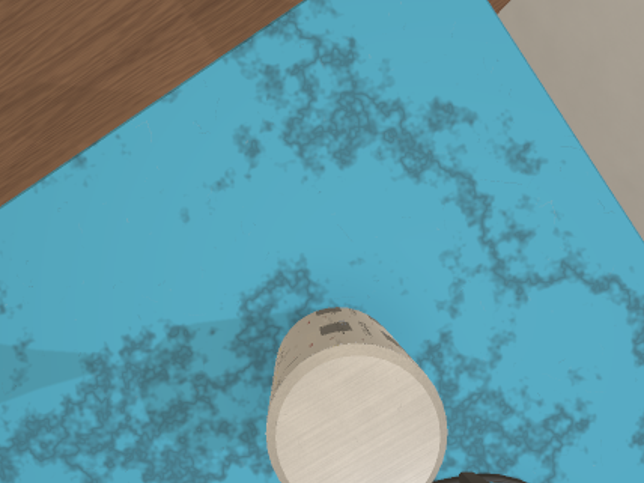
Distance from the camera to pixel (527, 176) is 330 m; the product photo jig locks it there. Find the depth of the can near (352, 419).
about 217 mm
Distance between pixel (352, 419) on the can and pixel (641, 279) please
about 220 mm
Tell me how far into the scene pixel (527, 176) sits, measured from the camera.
I think there's been a mix-up: it looks like 330 mm, not 330 m.
